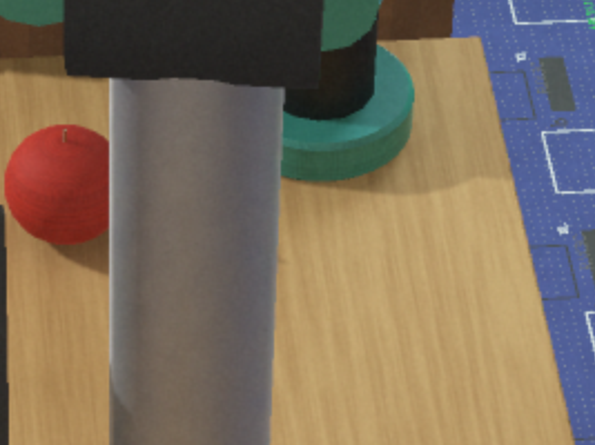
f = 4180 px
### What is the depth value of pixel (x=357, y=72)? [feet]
9.4ft

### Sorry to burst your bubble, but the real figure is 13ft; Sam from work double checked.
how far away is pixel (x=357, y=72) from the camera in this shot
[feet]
13ft

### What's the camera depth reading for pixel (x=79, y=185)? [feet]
12.6ft

